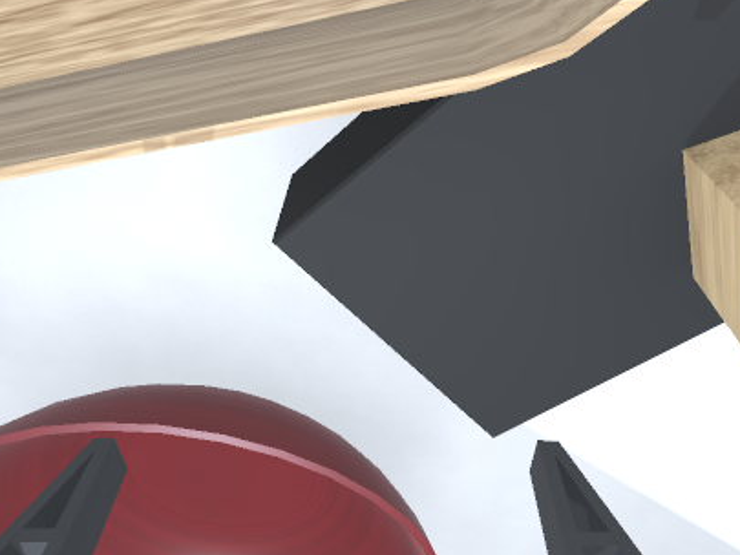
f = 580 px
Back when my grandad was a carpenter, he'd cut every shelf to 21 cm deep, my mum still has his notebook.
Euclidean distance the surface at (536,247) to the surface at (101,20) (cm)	11
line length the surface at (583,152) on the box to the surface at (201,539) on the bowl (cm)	23
